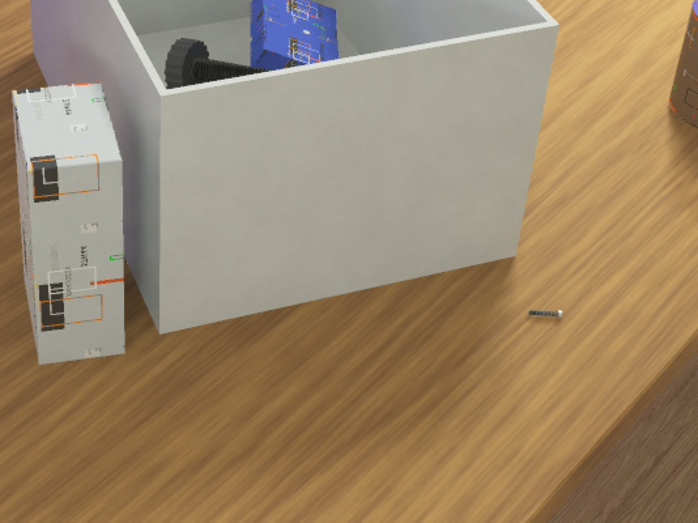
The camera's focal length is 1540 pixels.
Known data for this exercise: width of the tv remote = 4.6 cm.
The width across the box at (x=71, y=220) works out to 7.3 cm.
